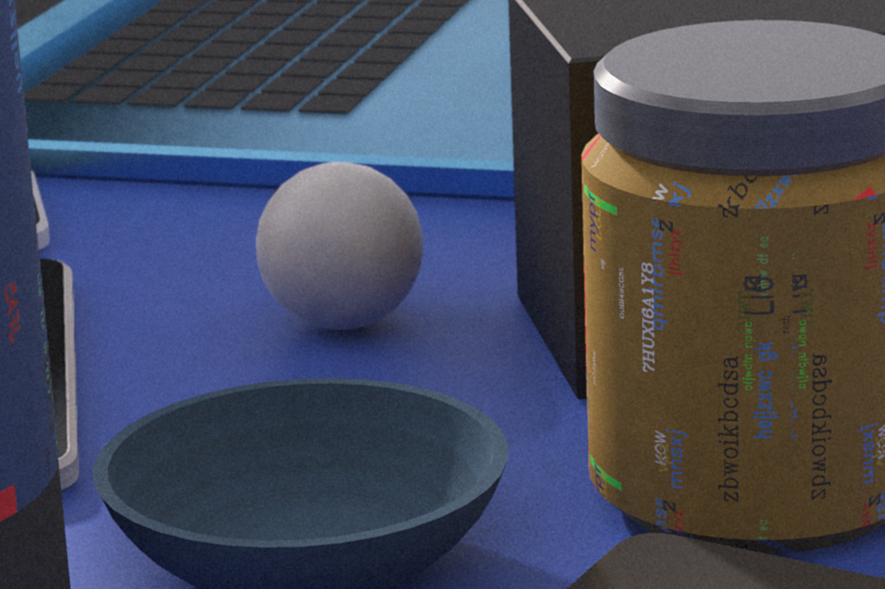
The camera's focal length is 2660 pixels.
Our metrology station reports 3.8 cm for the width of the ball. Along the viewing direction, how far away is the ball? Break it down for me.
Real span = 3.8 cm, as given
Endpoints: (256, 245), (422, 245)
Apparent span = 422 − 256 = 166 px
Depth = focal length × real span / apparent span = 2660 × 3.8 / 166 = 60.9 cm
